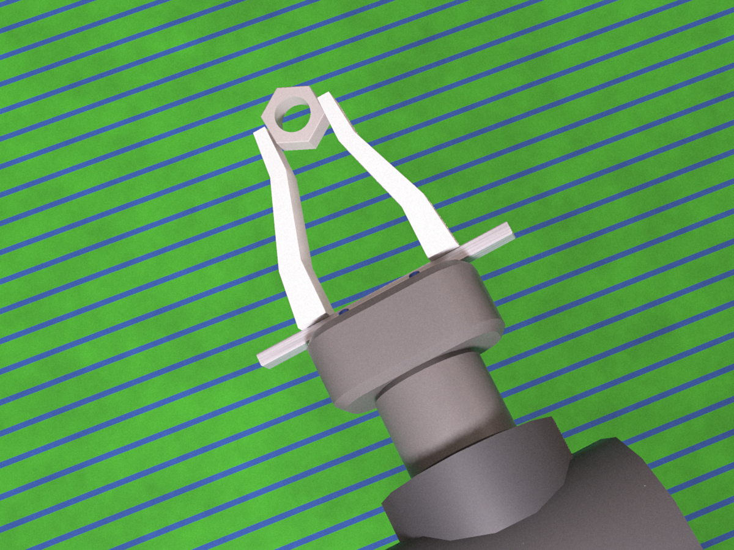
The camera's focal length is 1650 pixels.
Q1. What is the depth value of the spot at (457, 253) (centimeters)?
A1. 70.9

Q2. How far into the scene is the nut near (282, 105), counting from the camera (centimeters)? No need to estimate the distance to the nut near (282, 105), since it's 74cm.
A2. 74

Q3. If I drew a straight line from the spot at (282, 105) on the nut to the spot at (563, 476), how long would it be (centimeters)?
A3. 21

